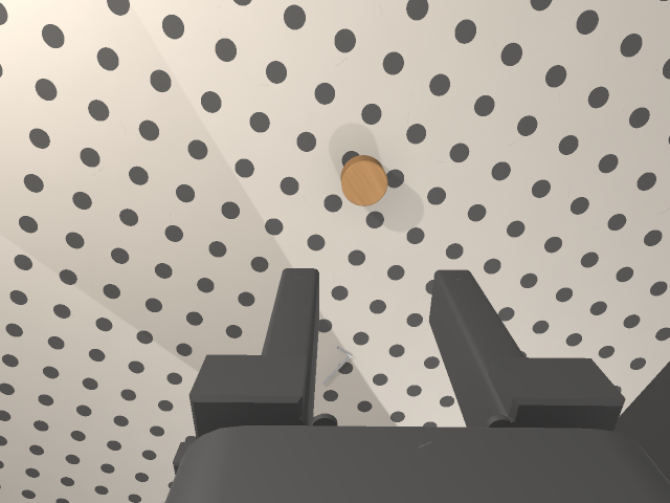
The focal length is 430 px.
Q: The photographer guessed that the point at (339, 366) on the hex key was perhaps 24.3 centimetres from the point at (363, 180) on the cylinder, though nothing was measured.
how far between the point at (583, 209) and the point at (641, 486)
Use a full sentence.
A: A string stretched from the point at (583, 209) to the point at (641, 486) would measure 42.2 centimetres.
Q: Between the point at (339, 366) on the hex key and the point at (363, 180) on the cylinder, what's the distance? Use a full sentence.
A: From the point at (339, 366) on the hex key to the point at (363, 180) on the cylinder it is 23 centimetres.
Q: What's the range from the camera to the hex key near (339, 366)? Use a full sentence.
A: The camera sees the hex key near (339, 366) at a depth of 50.3 centimetres.
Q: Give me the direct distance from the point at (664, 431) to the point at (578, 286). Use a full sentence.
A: Between the point at (664, 431) and the point at (578, 286), the distance is 188.7 centimetres.
